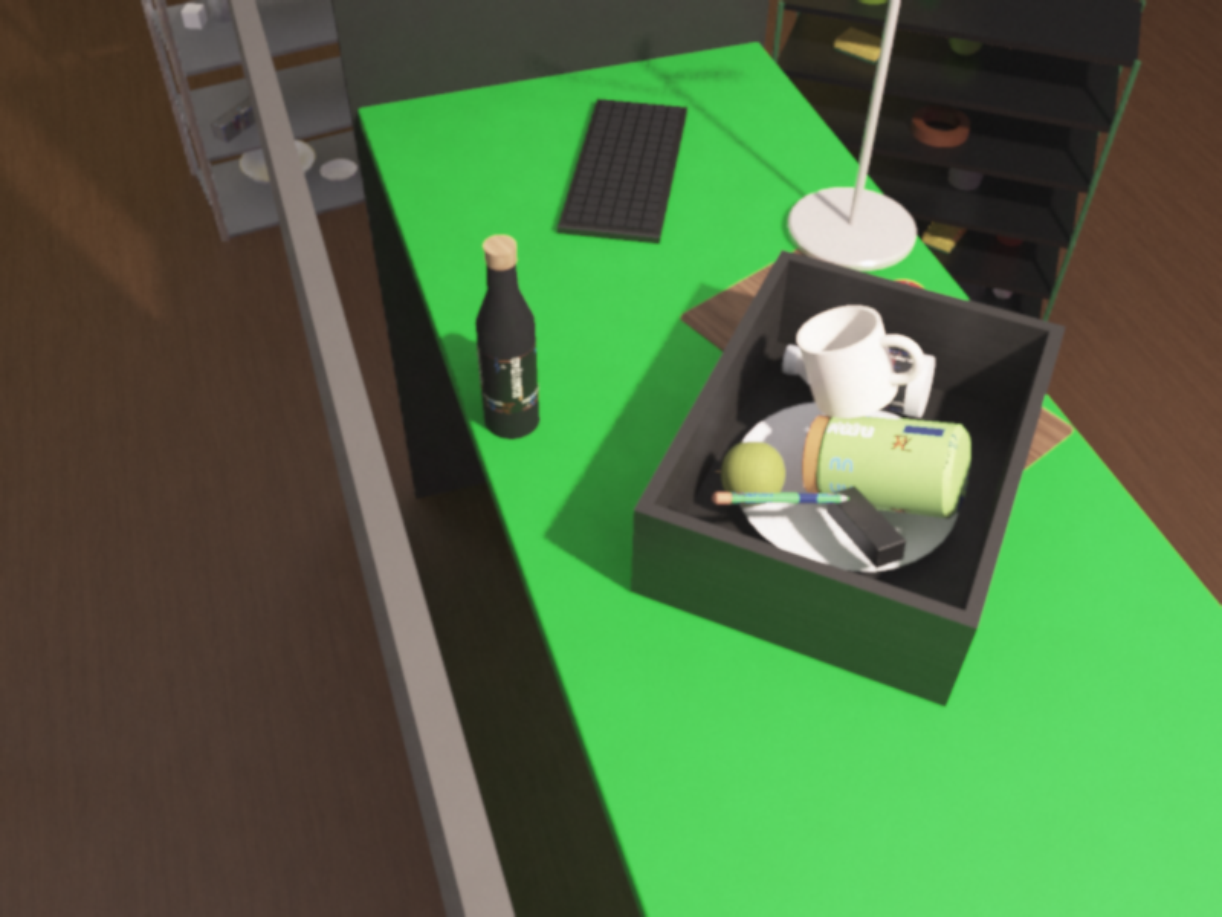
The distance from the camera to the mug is 112.3 cm.
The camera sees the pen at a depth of 107.7 cm.
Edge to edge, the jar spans 8.3 cm.
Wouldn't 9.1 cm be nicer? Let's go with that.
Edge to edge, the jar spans 8.3 cm.
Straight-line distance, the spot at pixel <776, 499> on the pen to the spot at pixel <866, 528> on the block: 8.8 cm.
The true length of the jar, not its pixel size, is 15.2 cm.
